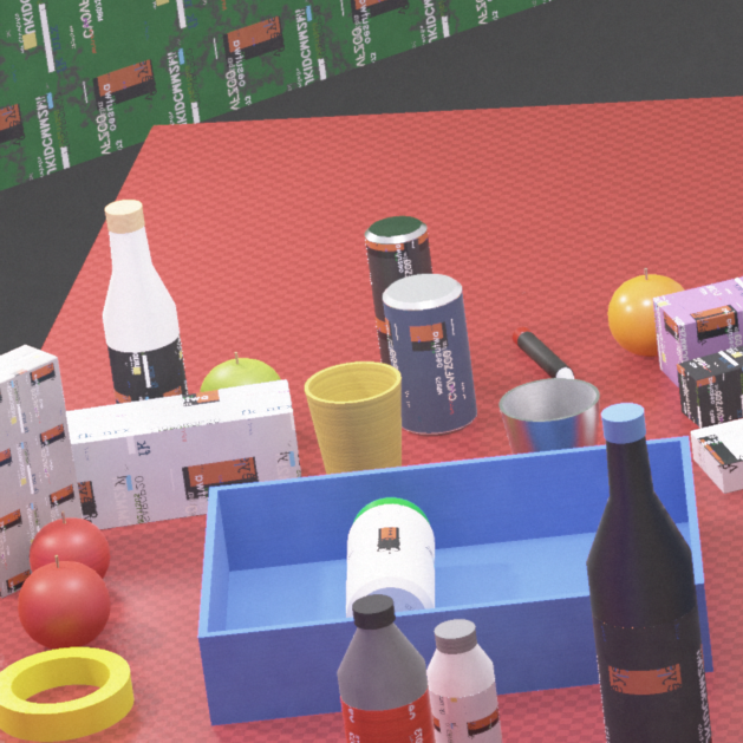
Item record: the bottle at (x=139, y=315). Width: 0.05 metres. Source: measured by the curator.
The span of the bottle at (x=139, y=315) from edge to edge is 0.05 metres.
